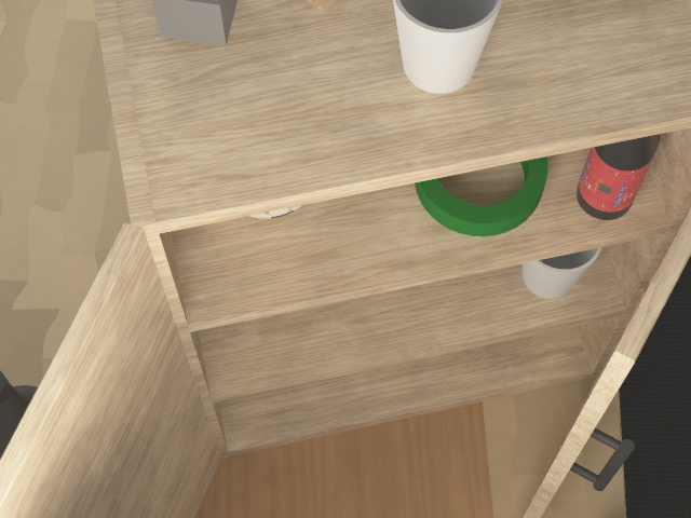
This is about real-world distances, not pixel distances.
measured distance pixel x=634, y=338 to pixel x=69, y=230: 83 centimeters
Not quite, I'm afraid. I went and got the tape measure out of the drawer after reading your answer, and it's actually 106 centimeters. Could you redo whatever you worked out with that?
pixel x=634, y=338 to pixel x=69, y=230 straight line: 106 centimeters
